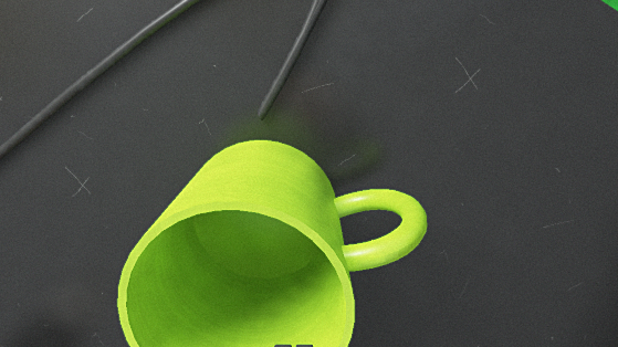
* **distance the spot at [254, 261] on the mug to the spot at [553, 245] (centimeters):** 17
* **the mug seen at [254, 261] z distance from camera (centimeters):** 25
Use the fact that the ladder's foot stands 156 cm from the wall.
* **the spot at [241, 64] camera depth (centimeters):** 22
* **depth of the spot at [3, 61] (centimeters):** 22
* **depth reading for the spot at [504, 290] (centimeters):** 26
